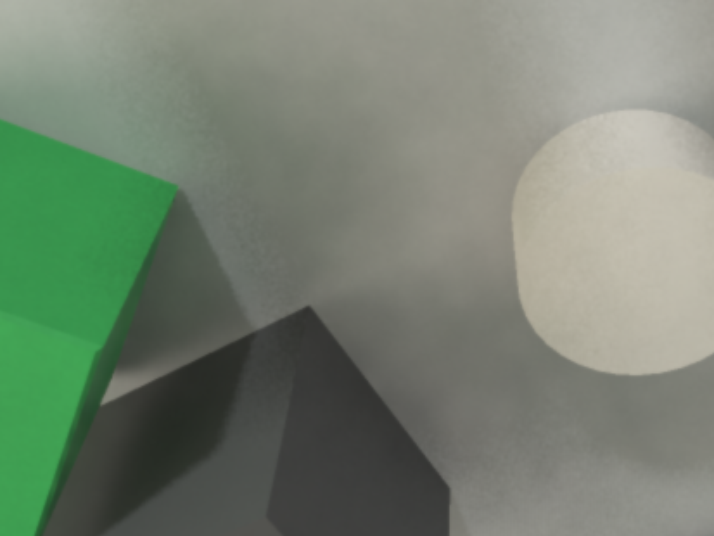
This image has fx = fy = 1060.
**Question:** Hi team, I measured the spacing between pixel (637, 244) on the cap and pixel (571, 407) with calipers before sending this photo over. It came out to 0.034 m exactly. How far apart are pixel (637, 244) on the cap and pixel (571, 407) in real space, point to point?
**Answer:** 0.034 m

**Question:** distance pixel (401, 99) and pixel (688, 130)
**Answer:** 0.029 m

